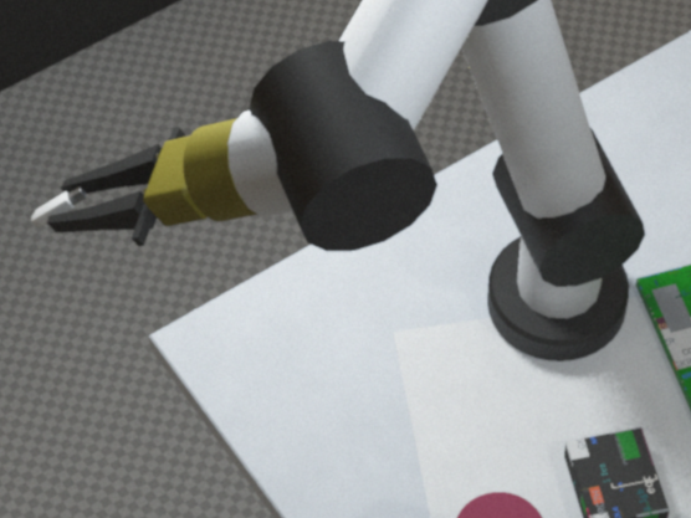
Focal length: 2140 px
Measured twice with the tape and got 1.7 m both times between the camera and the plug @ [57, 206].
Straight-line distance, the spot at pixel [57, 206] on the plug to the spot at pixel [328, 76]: 0.29 m.
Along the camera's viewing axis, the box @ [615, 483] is 1.97 m out.
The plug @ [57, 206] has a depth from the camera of 1.7 m.
